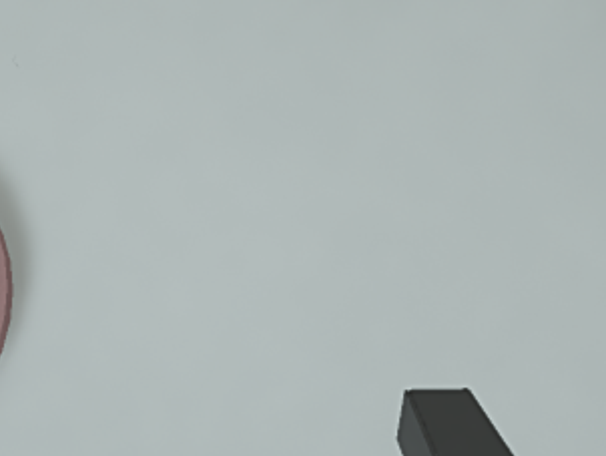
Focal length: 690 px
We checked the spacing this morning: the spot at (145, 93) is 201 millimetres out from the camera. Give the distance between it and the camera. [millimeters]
It's 201 millimetres away.
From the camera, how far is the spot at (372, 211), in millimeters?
191 millimetres.
